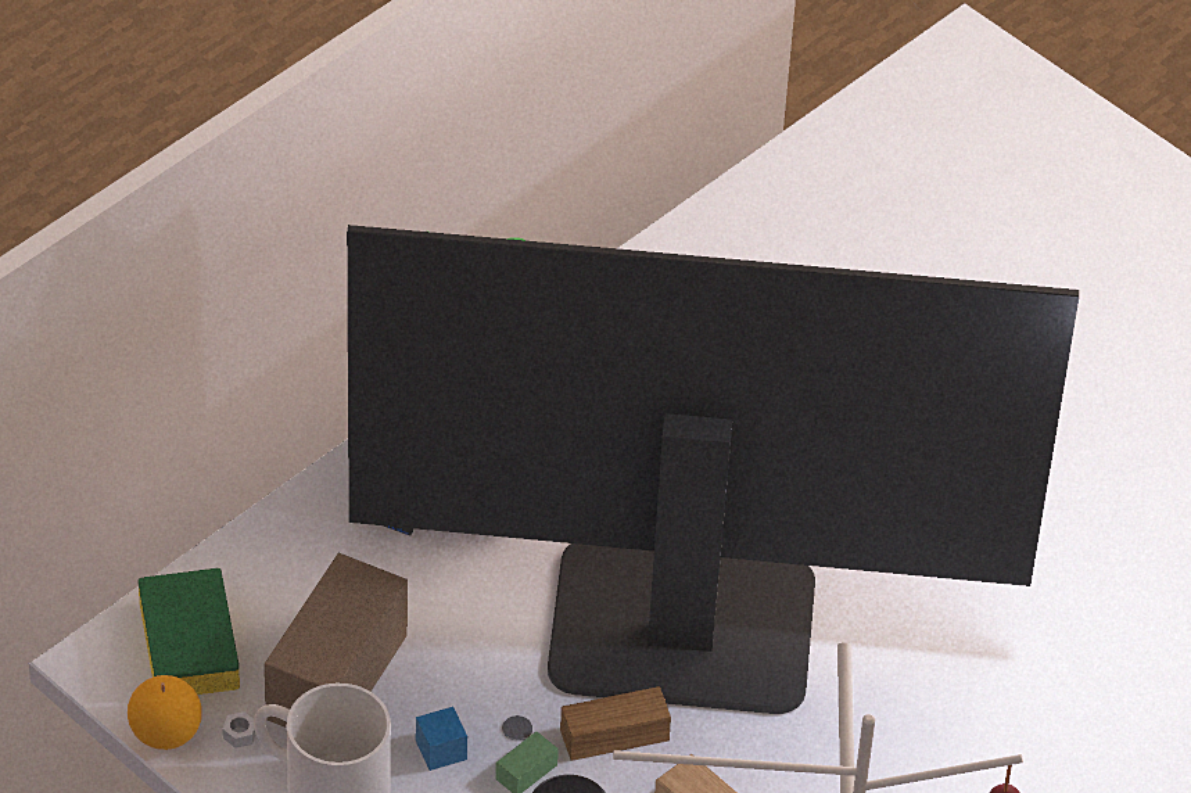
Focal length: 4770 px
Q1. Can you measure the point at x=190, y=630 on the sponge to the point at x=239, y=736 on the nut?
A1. 0.11m.

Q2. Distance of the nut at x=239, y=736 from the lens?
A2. 4m.

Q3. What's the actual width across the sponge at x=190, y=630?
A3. 0.07m.

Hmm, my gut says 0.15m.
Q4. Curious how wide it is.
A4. 0.07m.

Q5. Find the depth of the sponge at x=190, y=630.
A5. 4.05m.

